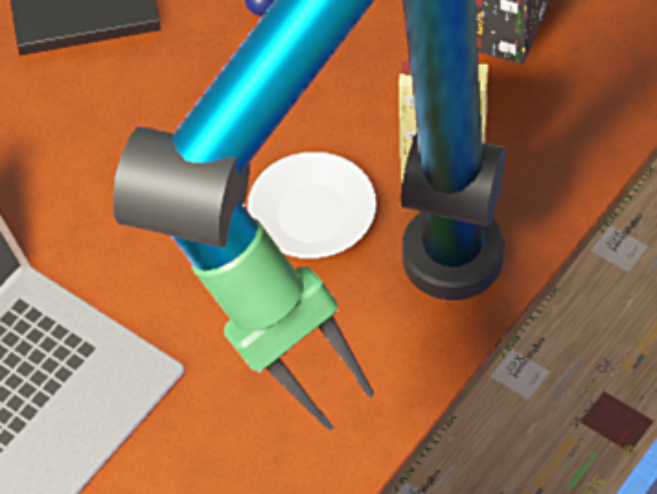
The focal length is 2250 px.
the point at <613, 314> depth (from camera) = 3.4 metres
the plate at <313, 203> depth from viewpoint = 2.6 metres
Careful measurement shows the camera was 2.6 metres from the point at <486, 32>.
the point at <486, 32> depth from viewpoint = 2.6 metres
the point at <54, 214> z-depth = 2.5 metres
